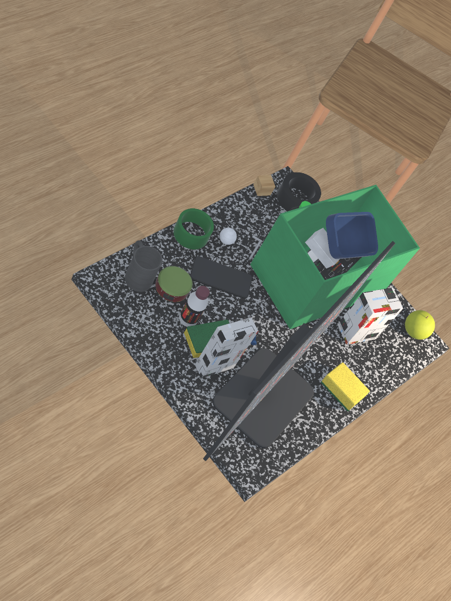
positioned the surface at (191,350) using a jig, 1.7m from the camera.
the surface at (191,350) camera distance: 1.7m
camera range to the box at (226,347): 1.6m
